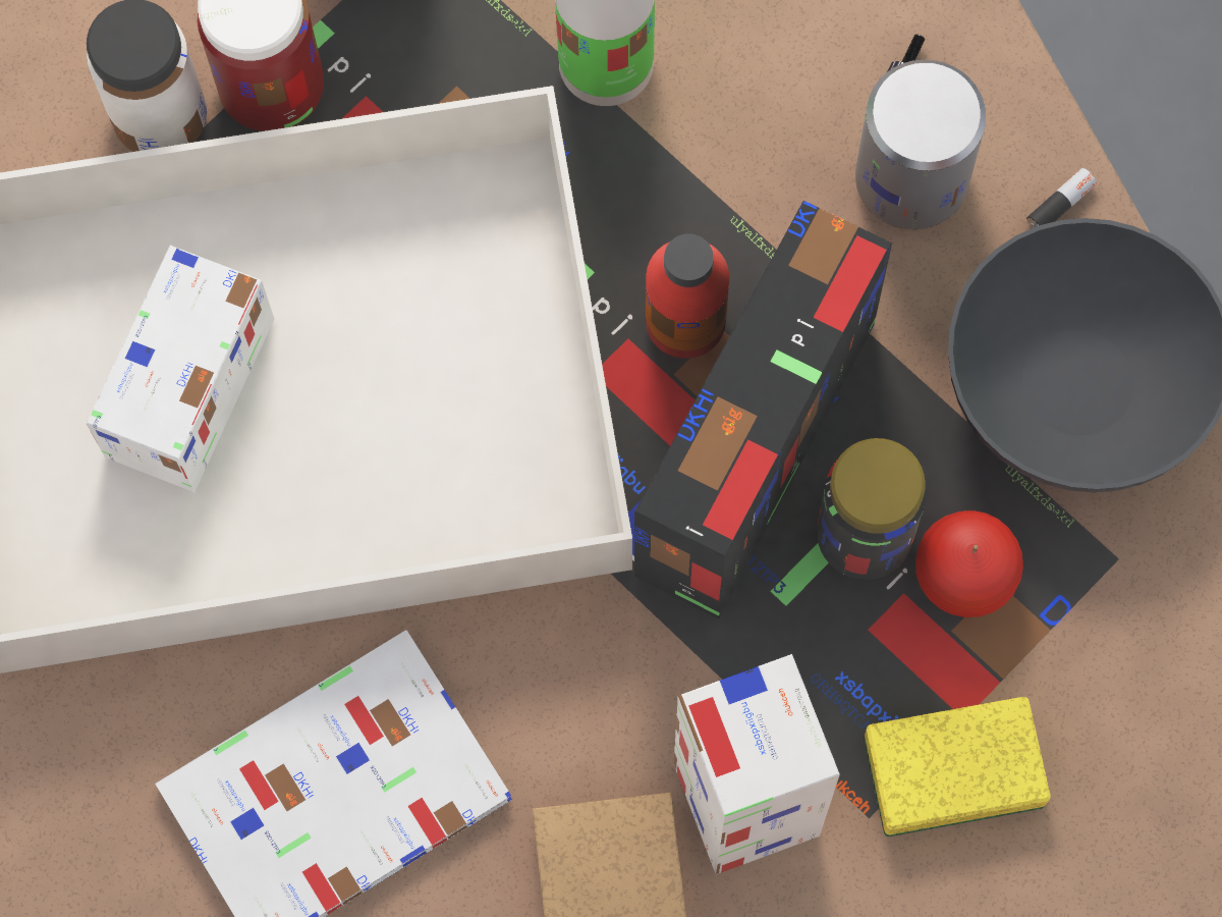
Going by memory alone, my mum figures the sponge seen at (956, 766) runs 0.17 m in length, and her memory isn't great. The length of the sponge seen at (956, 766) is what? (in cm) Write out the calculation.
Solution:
Distance from the camera ≈ 190.9 cm
Edges: (872, 781), (1040, 751)
Size in the image = √((1040 − 872)² + (781 − 751)²) = 171 px
Focal length ≈ 3150 px
Actual size = distance from the camera × size in the image ÷ focal length = 190.9 × 171 ÷ 3150 = 10.4 cm
